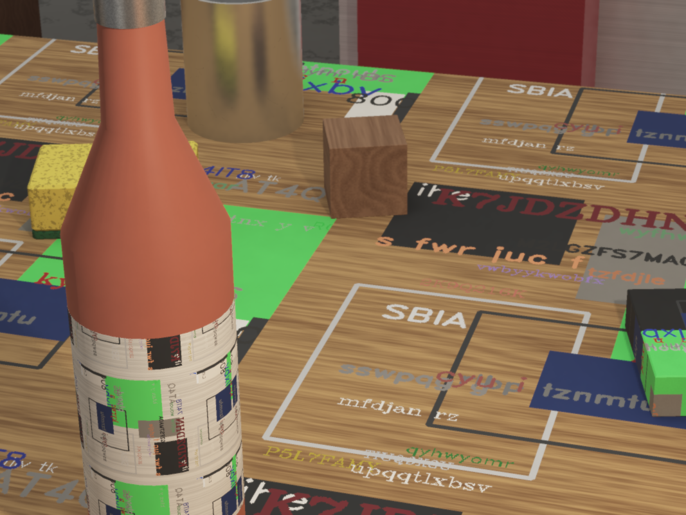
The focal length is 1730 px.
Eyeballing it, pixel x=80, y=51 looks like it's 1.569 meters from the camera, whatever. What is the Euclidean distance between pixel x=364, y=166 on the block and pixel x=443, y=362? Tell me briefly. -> They're about 0.206 meters apart.
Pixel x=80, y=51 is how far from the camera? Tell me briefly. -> Estimated at 1.503 meters.
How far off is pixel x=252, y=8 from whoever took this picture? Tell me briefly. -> The camera is 1.272 meters from pixel x=252, y=8.
